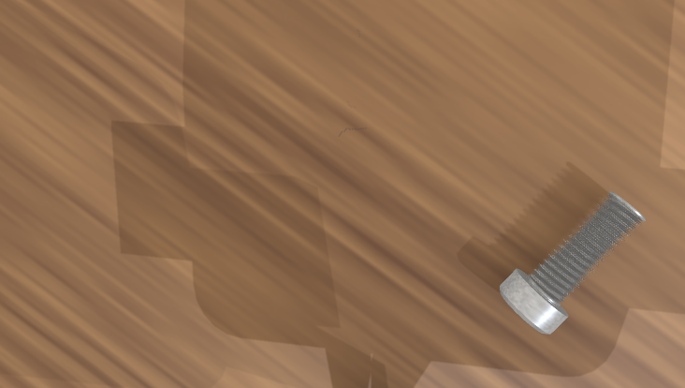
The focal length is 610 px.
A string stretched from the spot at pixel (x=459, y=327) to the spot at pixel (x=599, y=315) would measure 3 centimeters.
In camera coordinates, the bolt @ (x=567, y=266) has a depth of 11 centimeters.
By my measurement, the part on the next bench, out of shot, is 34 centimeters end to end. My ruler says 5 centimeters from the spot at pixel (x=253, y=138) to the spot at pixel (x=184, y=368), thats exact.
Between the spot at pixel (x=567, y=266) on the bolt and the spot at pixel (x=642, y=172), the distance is 2 centimeters.
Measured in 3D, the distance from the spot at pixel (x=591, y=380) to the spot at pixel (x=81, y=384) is 10 centimeters.
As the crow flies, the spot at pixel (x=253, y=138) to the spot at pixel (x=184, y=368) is 5 centimeters.
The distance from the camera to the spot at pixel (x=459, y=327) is 12 centimeters.
